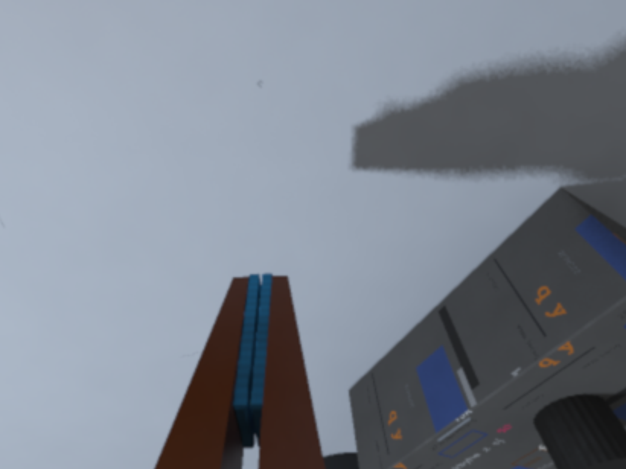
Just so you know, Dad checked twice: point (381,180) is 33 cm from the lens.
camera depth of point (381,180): 33 cm
